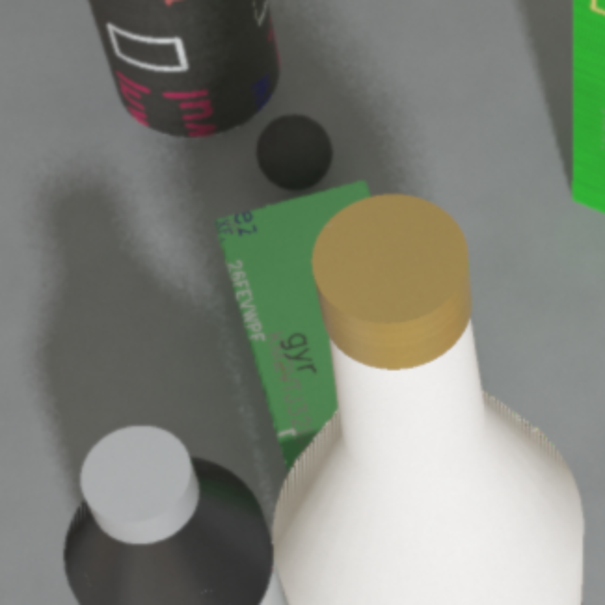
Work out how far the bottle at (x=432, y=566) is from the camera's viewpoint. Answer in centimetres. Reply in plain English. The depth of the bottle at (x=432, y=566) is 43.1 centimetres.
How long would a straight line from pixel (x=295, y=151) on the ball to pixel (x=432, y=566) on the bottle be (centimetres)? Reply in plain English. The distance from pixel (x=295, y=151) on the ball to pixel (x=432, y=566) on the bottle is 33.1 centimetres.
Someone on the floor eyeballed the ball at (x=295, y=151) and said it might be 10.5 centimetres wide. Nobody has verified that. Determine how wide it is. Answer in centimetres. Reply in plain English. The width of the ball at (x=295, y=151) is 2.8 centimetres.
